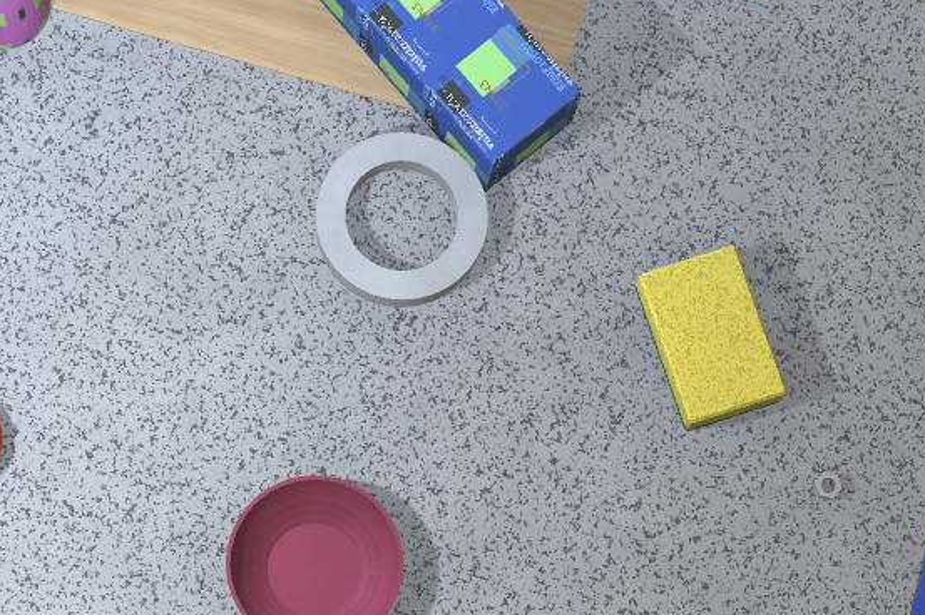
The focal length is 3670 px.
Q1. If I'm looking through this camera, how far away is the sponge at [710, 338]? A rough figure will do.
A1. Roughly 244 cm.

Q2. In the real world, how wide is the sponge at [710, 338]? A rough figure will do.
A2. Roughly 7 cm.

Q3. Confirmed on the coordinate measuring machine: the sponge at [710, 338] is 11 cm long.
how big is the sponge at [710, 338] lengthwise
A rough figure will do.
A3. 11 cm.

